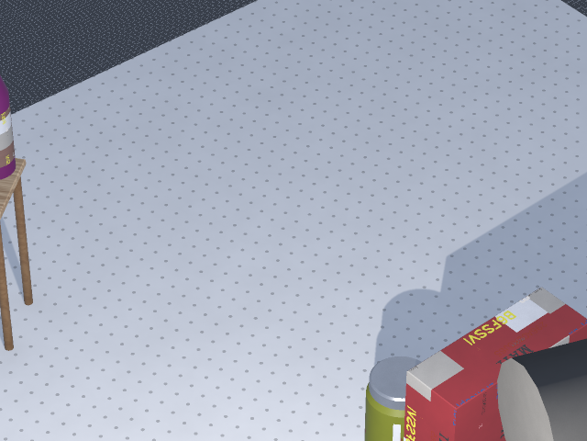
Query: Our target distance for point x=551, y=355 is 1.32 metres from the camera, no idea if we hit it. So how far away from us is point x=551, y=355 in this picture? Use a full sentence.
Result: Relative to the camera, point x=551, y=355 sits at a depth of 1.6 metres.
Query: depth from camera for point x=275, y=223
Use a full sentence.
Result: Point x=275, y=223 has a depth from the camera of 2.52 metres.
